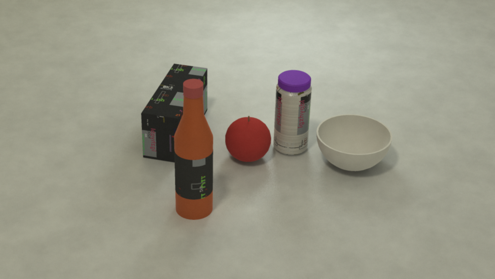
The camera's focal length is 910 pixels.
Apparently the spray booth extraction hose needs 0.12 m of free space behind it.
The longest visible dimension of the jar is 0.15 m.
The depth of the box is 1.54 m.
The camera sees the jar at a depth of 1.55 m.
